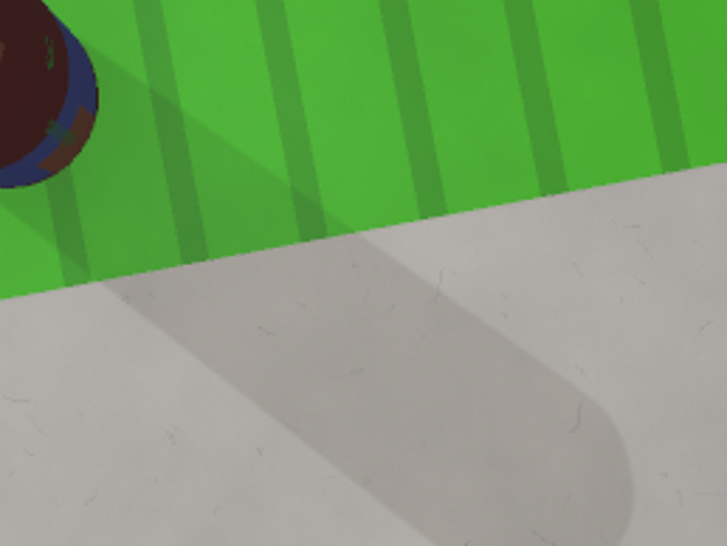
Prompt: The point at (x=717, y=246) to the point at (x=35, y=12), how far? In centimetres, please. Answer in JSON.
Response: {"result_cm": 20.4}

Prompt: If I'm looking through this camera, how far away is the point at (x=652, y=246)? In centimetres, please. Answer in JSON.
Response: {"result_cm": 35.8}

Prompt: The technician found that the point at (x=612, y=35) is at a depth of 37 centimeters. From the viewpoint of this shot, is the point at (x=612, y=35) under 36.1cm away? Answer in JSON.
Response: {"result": false}

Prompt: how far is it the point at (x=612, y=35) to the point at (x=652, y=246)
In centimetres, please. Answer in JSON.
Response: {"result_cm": 6.4}

